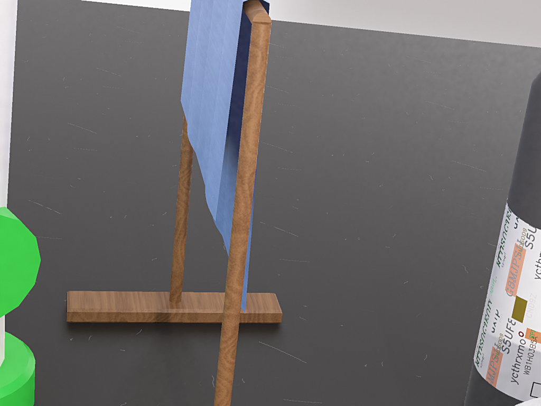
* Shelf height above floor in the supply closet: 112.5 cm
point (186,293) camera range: 81.8 cm.
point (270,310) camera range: 80.8 cm.
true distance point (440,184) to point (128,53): 52 cm.
